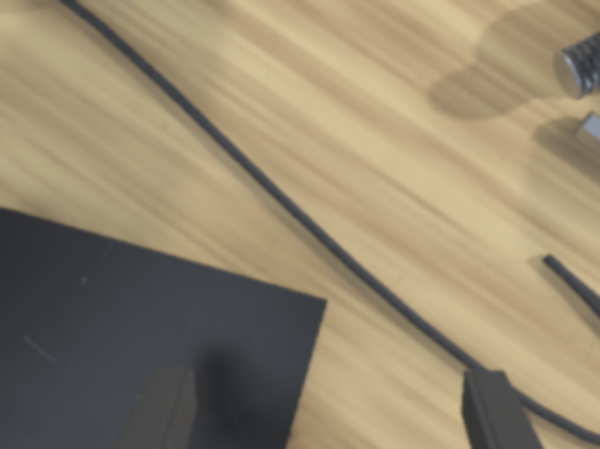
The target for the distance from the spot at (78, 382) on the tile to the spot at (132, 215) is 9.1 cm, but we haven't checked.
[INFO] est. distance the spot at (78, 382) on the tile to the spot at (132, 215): 4.7 cm.
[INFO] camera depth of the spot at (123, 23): 23.1 cm.
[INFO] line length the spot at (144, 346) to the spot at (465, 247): 8.9 cm.
